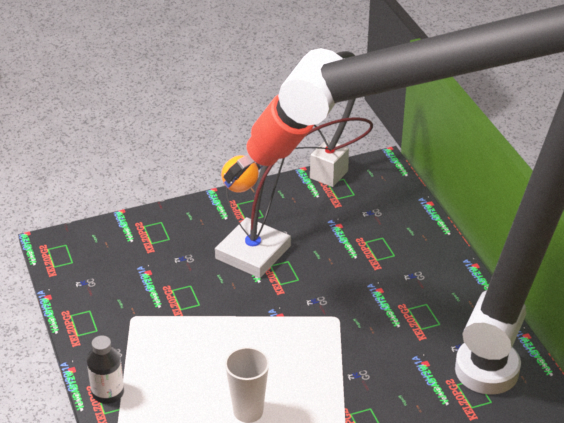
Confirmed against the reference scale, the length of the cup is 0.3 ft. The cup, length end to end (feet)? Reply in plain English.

The stated value is 0.3 ft.

